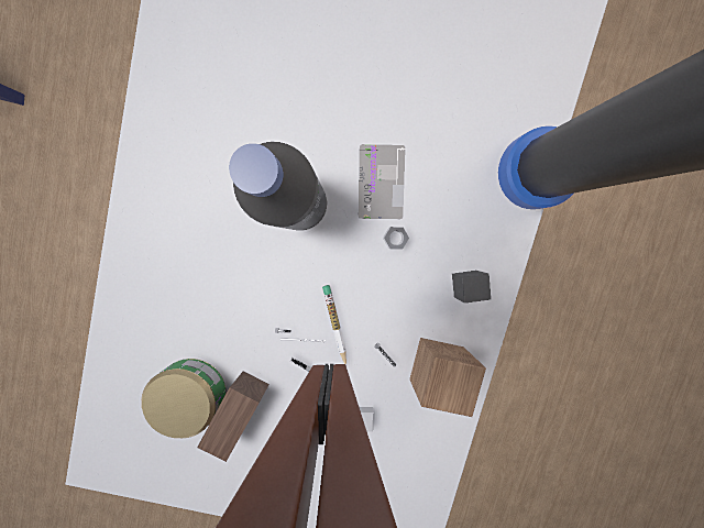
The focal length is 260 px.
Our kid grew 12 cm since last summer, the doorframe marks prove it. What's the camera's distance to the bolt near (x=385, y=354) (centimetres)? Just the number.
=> 32.5
